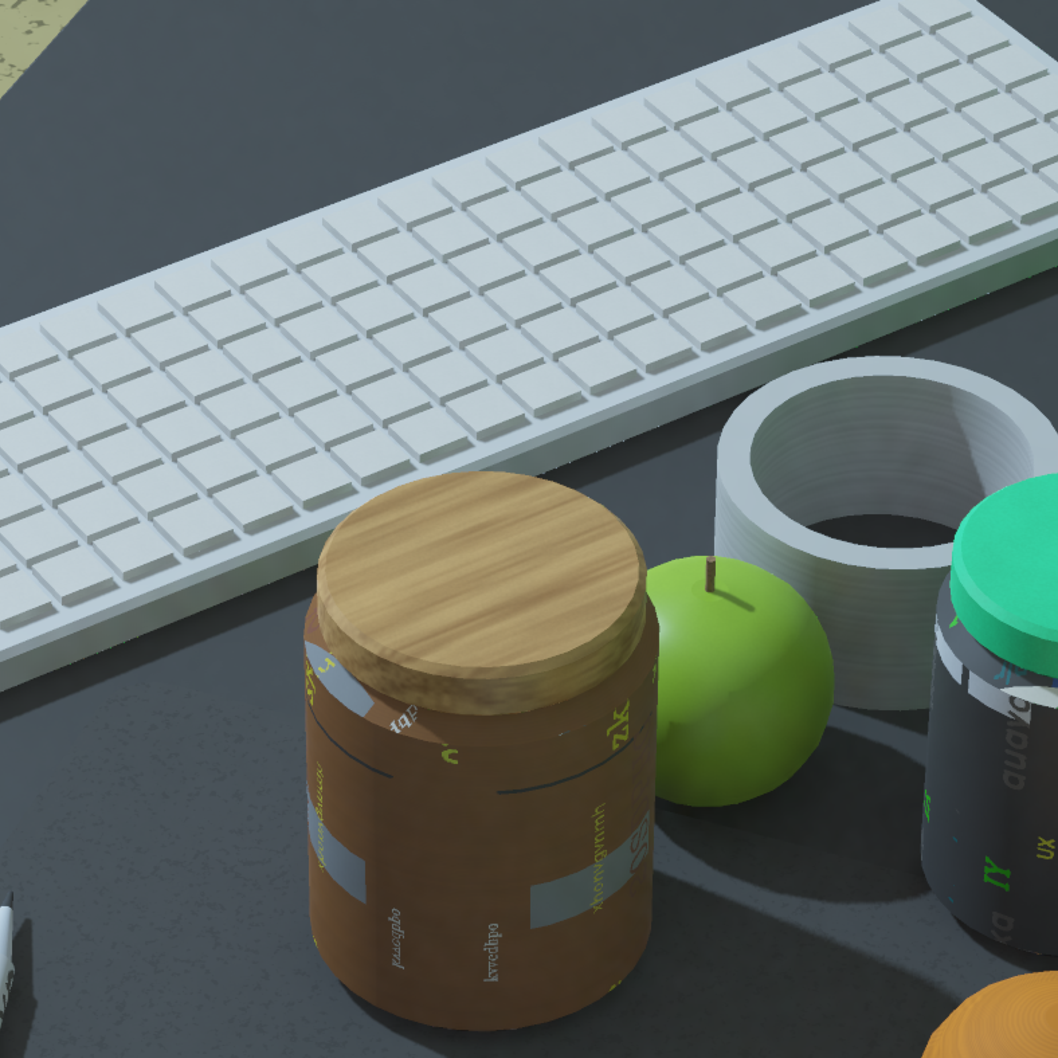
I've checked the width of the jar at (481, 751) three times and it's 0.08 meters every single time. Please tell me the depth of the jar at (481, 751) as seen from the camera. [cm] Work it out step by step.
Actual size = 8.0 cm (given)
Edge pixels: (306, 751), (655, 751)
Apparent size = 655 − 306 = 349 px
Focal length ≈ 5760 px
Distance from the camera = focal length × actual size / apparent size = 5760 × 8.0 / 349 = 132.0 cm
